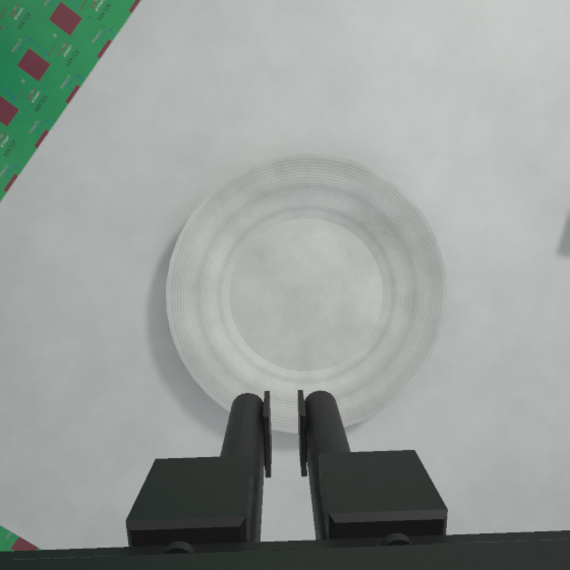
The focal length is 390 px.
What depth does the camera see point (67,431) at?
about 323 millimetres
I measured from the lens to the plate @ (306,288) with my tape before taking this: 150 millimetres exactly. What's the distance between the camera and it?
150 millimetres
